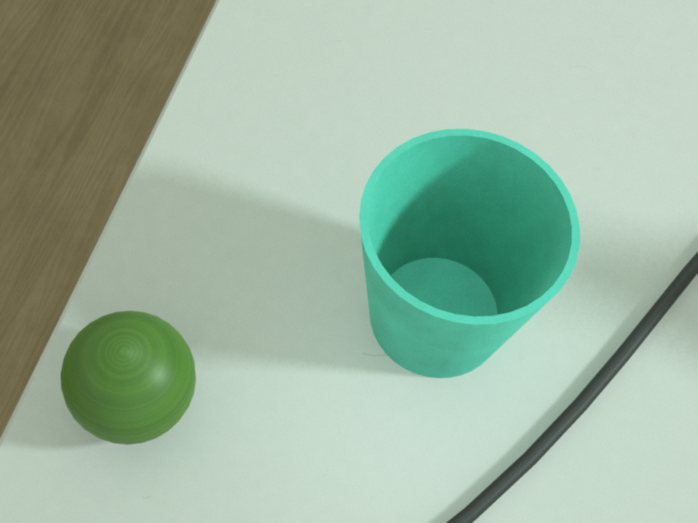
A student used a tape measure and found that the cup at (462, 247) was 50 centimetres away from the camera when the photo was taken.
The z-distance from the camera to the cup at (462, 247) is 50 centimetres.
